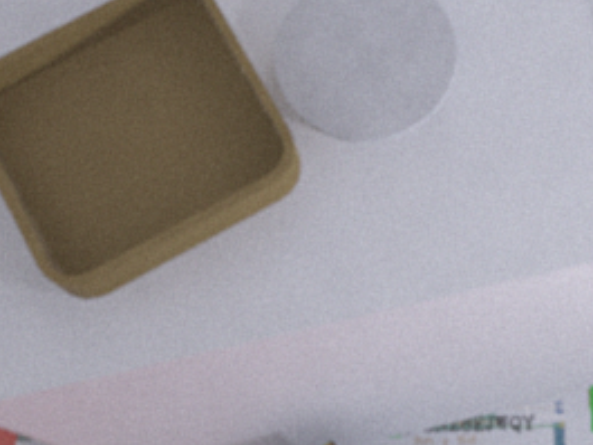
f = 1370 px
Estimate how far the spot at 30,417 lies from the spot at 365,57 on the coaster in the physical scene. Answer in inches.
9 inches
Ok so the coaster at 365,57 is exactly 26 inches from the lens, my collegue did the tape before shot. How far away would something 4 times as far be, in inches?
104 inches
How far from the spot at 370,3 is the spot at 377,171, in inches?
3 inches
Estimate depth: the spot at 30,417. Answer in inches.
27 inches
